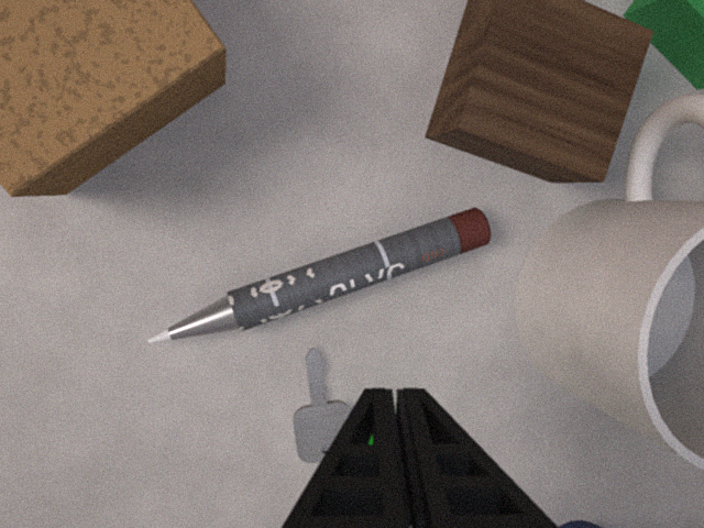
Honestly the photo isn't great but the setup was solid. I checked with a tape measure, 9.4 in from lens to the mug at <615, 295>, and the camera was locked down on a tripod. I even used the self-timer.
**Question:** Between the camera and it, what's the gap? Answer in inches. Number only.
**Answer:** 9.4

